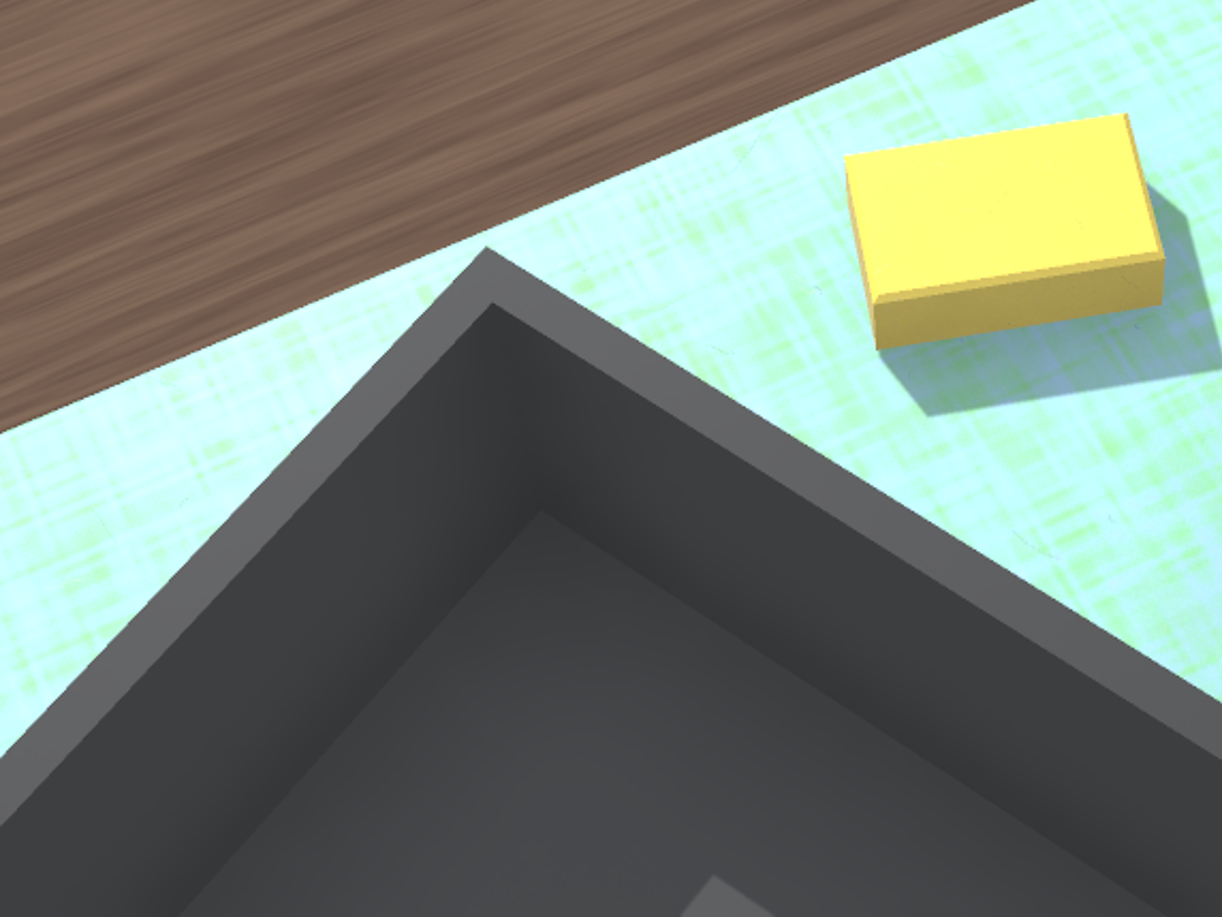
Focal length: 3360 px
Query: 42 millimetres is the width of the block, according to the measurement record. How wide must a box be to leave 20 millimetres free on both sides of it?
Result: 82 millimetres.
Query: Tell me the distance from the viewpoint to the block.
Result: 699 millimetres.
